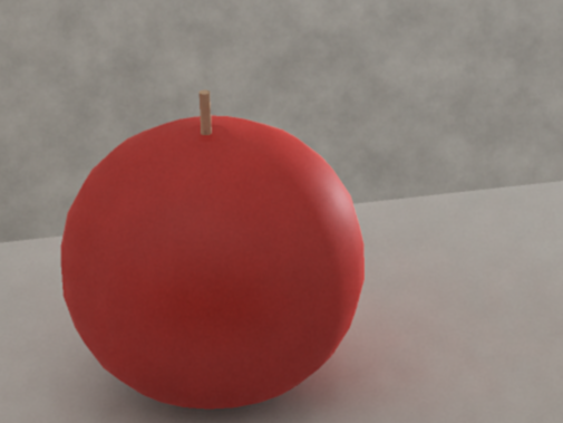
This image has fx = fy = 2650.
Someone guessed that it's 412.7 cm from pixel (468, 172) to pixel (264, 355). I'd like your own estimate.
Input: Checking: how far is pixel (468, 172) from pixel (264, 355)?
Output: 258.8 cm
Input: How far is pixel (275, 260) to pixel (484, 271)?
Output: 11.2 cm
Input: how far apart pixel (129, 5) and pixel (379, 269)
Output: 241.2 cm
